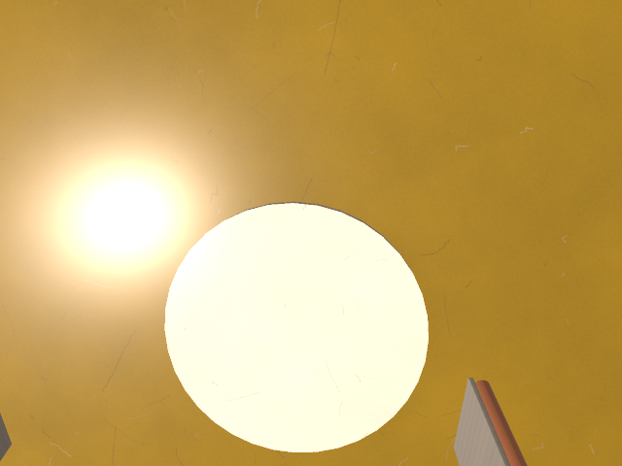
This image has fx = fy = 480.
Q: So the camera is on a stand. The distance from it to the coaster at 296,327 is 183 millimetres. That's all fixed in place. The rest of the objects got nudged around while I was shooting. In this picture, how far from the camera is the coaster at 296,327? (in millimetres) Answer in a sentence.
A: The distance between the lens and the coaster at 296,327 is 183 millimetres.
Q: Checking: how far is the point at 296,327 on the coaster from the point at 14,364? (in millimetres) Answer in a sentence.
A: The distance from the point at 296,327 on the coaster to the point at 14,364 is 122 millimetres.
